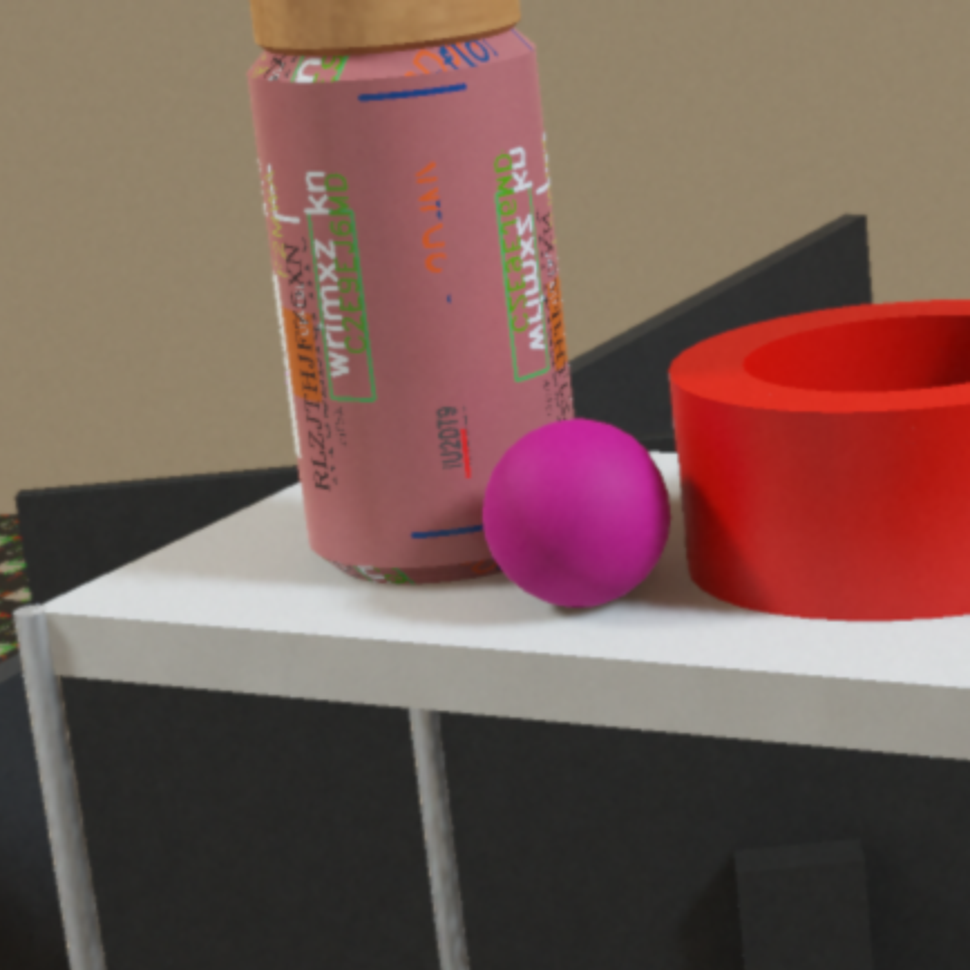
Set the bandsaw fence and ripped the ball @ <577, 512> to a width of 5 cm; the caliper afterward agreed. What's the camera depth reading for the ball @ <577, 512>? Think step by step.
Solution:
Actual size = 5.0 cm (from the question)
Edge pixels: (483, 514), (669, 514)
Size in the image = 669 - 483 = 186 px
Focal length ~ 3040 px
Distance from the camera = focal length * actual size / size in the image = 3040 * 5.0 / 186 = 81.7 cm
